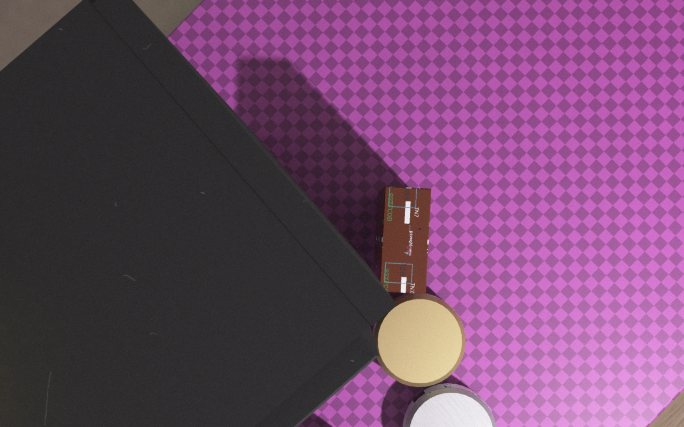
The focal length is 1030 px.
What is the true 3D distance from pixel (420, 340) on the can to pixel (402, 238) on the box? 15.9 centimeters
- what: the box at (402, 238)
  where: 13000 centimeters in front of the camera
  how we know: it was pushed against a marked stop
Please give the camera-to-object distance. That 13000 centimeters doesn't fit this picture. I'd estimate 81.3 centimeters.
